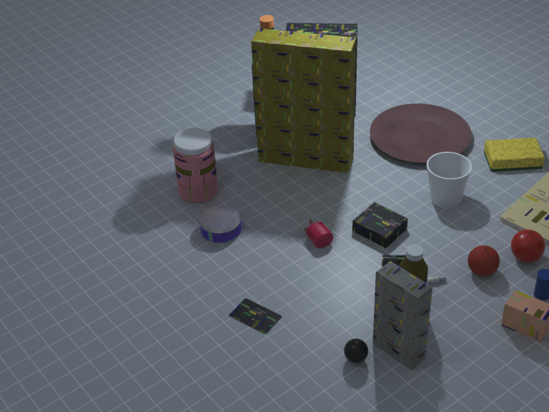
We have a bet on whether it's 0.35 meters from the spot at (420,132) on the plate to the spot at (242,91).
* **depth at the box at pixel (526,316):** 1.65 meters
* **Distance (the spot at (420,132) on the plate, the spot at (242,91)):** 0.46 meters
